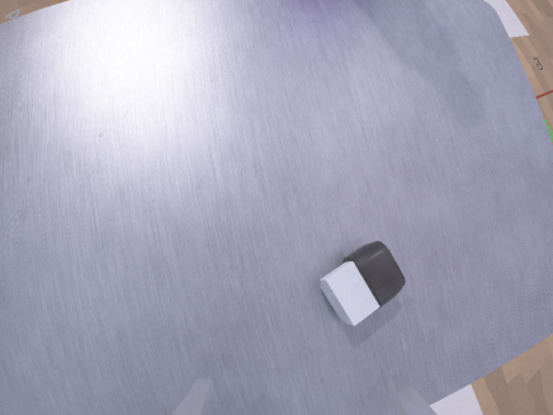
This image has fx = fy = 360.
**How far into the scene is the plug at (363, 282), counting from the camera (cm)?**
14.6cm

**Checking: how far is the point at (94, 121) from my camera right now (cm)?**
15.5cm

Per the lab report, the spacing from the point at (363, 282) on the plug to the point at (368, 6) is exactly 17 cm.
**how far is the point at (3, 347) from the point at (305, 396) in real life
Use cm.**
14.4cm

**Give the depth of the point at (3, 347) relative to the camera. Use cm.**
12.2cm

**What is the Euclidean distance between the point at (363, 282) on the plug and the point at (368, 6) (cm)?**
17cm

